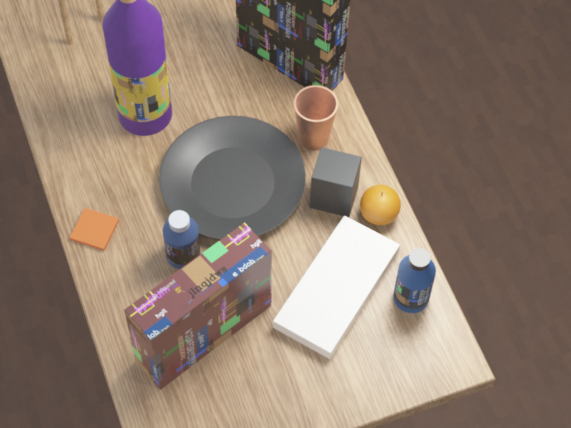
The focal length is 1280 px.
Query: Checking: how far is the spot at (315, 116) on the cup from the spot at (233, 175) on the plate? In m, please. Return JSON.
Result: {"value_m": 0.16}
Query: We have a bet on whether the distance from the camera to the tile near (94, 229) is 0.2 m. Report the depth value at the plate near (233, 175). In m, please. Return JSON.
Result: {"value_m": 2.01}
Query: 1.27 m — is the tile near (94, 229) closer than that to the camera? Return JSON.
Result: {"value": false}
